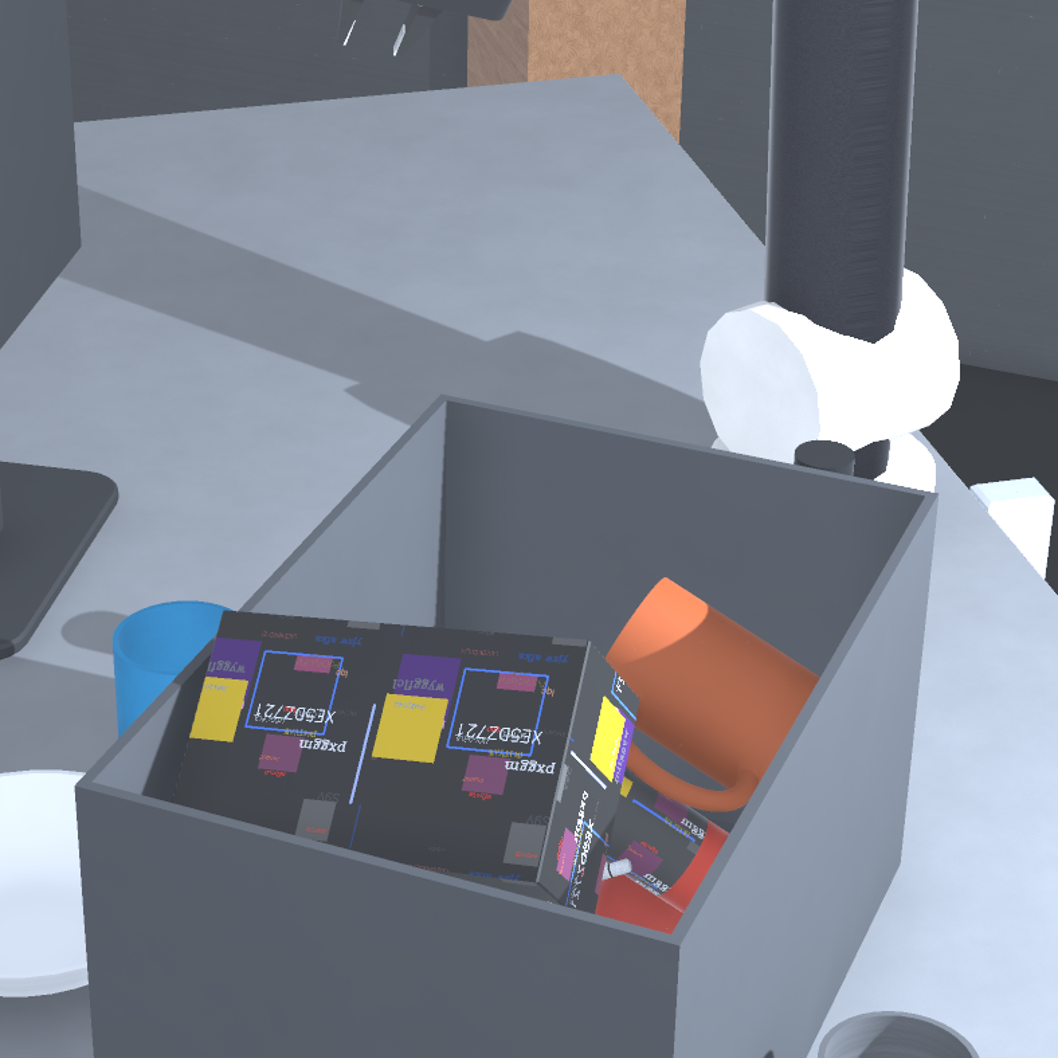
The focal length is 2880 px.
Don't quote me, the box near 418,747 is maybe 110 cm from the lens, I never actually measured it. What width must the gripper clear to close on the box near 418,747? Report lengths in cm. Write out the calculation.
Distance from the camera: about 118.3 cm
Endpoints: (383, 858), (443, 628)
Apparent size = sqrt((443 - 383)^2 + (858 - 628)^2) = 238 px
Real size = distance from the camera * apparent size / focal length = 118.3 * 238 / 2880 = 9.8 cm
